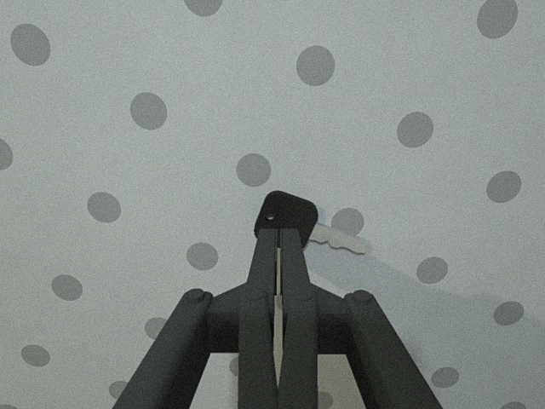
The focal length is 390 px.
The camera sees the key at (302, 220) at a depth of 15 cm.
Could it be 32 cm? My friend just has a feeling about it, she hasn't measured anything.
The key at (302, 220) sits 15 cm from the camera.
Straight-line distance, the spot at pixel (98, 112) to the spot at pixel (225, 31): 5 cm.
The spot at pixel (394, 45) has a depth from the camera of 13 cm.
